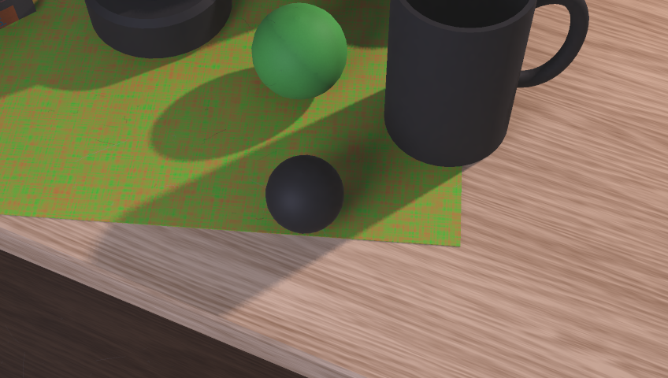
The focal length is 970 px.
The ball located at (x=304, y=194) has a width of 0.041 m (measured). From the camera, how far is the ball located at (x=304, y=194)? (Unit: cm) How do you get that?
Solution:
Real size = 4.1 cm (given)
Edge pixels: (277, 166), (331, 221)
Size in the image = √((331 - 277)² + (221 - 166)²) = 77 px
Distance from the camera = focal length · real size / size in the image = 970 · 4.1 / 77 = 51.6 cm
